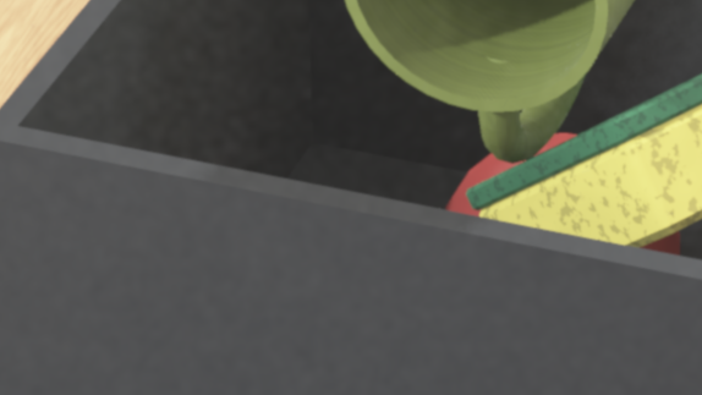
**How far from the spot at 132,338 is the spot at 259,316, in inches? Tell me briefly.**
Taking depth into account, the spot at 259,316 and the spot at 132,338 are 1.4 in apart.

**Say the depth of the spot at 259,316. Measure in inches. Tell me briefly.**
The camera sees the spot at 259,316 at a depth of 40.7 in.

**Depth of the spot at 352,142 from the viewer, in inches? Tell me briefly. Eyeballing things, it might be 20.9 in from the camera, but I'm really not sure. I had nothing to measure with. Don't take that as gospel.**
The depth of the spot at 352,142 is 48.9 in.

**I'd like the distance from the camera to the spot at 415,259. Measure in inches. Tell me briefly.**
The distance from the camera to the spot at 415,259 is 39.7 in.

